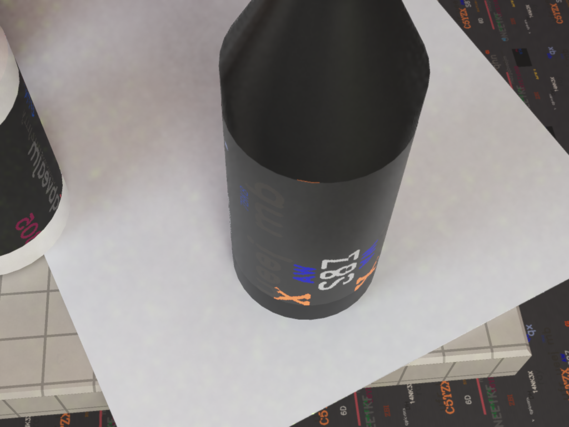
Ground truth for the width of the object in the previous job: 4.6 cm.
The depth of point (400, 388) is 104.3 cm.
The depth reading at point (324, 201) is 23.7 cm.
